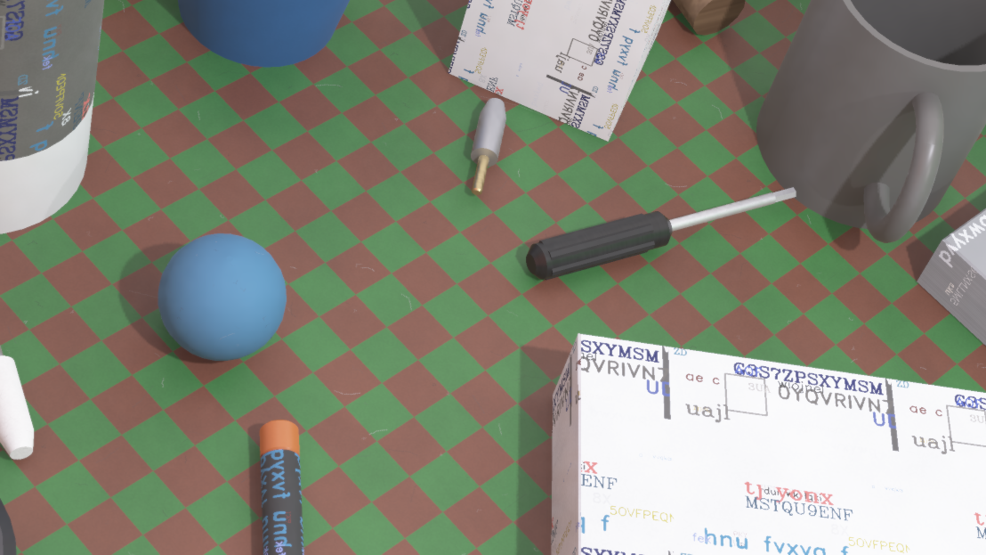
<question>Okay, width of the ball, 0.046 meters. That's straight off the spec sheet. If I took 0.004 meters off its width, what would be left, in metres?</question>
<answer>0.042</answer>
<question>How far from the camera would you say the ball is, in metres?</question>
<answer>0.787</answer>
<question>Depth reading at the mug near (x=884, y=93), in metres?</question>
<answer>0.881</answer>
